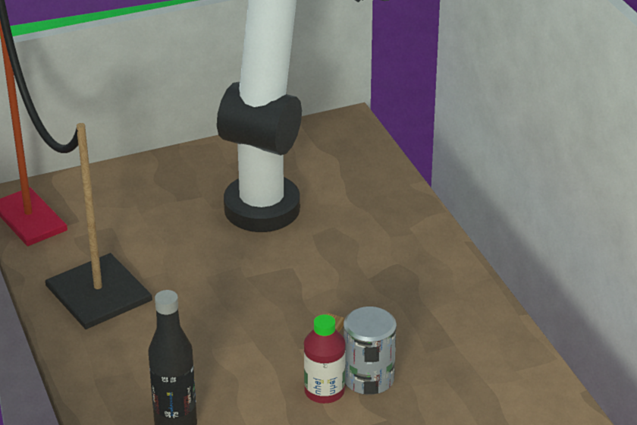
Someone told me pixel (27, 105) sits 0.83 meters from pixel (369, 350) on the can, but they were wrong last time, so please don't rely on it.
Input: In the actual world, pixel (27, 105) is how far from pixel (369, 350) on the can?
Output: 0.65 meters.
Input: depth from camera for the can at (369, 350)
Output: 2.25 meters.
